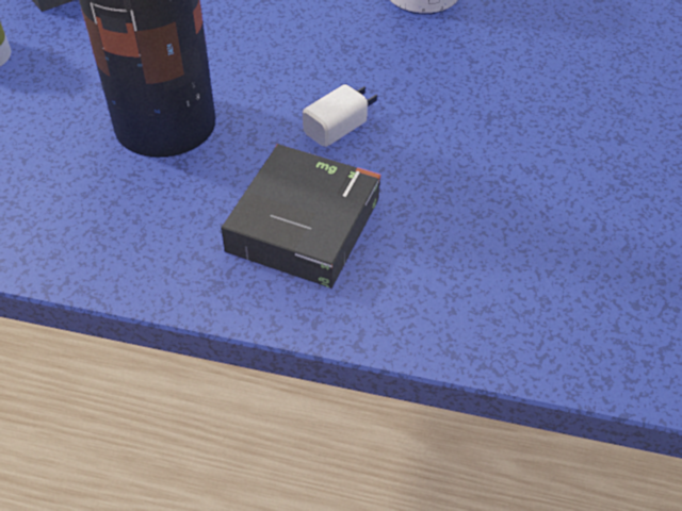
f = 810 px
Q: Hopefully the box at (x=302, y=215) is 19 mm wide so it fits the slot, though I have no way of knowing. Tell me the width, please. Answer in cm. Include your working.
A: Depth ≈ 52.5 cm
Opposite edges: (244, 193), (360, 233)
Size in the image = √((360 − 244)² + (233 − 193)²) = 123 px
Real size = depth × size in the image / focal length = 52.5 × 123 / 810 = 8.0 cm
